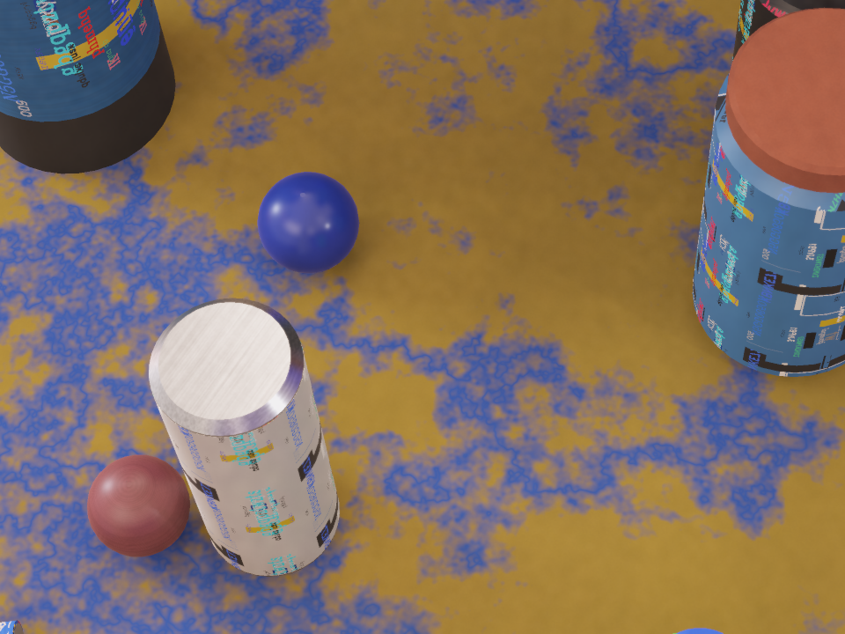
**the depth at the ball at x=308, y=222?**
30.6 inches

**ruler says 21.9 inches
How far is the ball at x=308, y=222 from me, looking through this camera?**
21.9 inches

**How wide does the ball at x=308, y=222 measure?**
1.2 inches

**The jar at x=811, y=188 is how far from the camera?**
18.5 inches

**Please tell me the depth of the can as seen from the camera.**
17.8 inches

